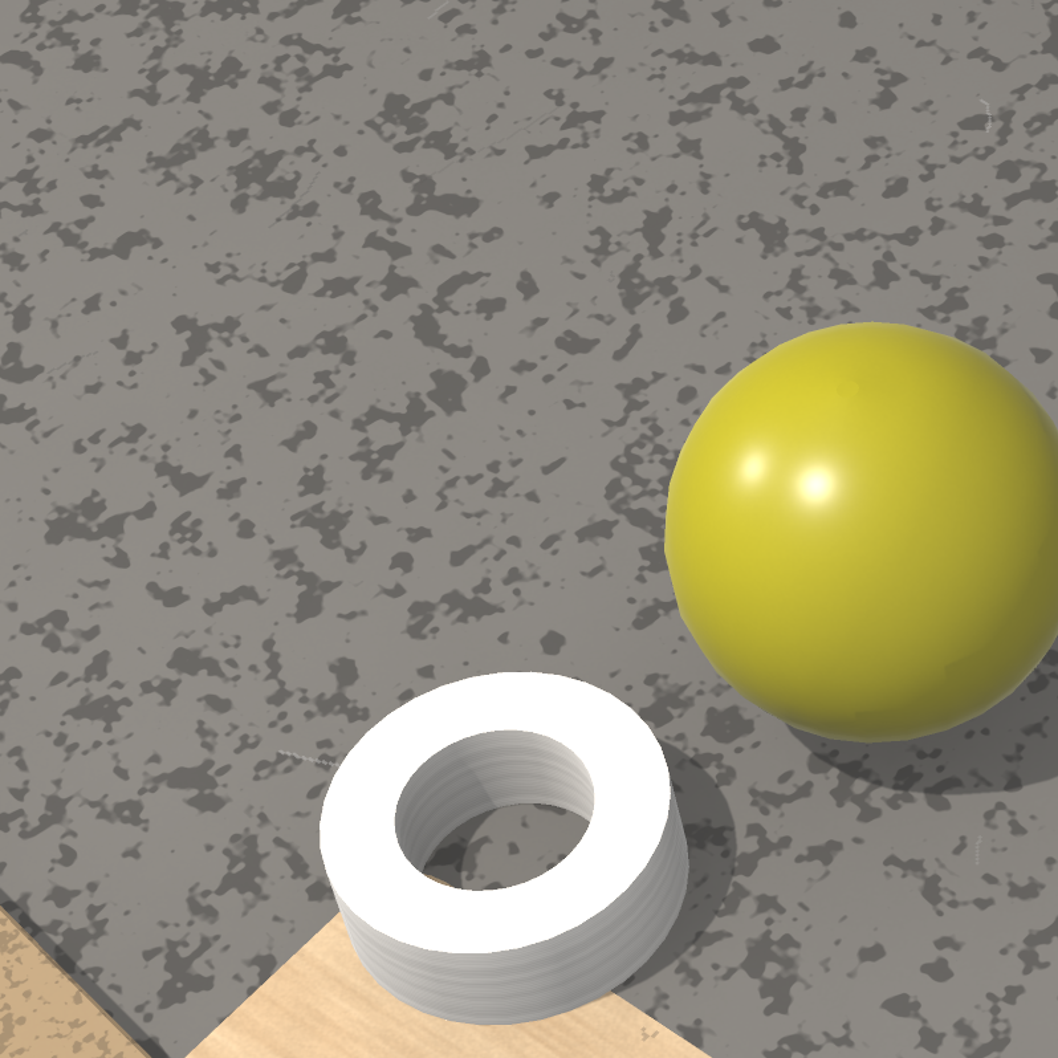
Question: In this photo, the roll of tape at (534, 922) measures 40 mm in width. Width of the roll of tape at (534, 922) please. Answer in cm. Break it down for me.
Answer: Real span = 4.0 cm (your figure)
Answer: 4.0 cm
